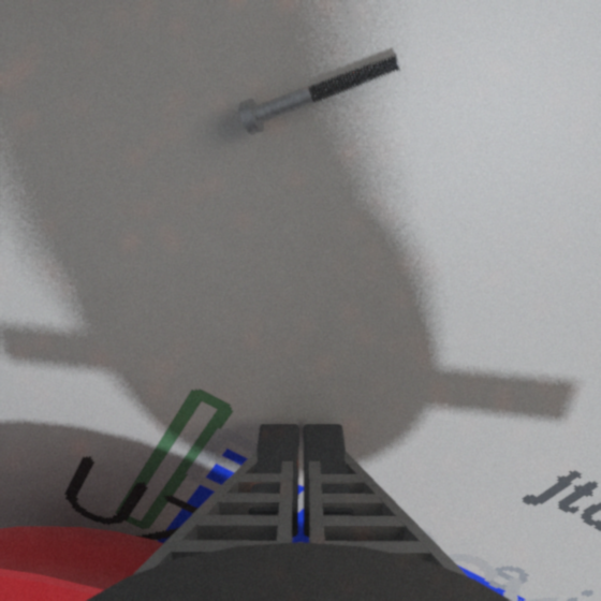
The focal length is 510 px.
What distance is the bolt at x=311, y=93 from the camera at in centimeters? About 8.3 centimeters.
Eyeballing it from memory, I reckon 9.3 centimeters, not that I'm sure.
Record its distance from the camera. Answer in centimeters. Somewhere near 8.3 centimeters.
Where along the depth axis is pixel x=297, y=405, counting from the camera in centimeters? It's about 12.5 centimeters away.
